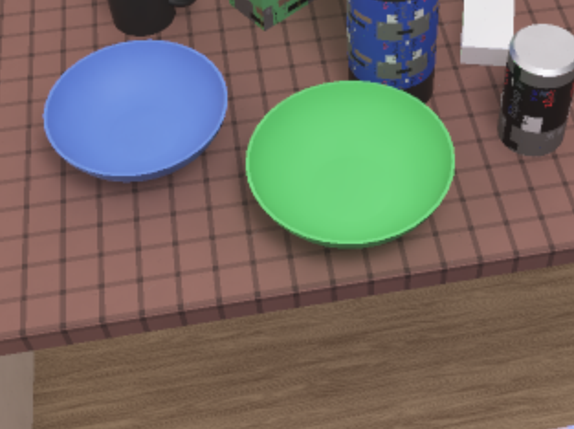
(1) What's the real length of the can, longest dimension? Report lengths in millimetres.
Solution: 131mm
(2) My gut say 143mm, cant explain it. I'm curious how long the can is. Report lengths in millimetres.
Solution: 131mm
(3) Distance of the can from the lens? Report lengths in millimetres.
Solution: 915mm
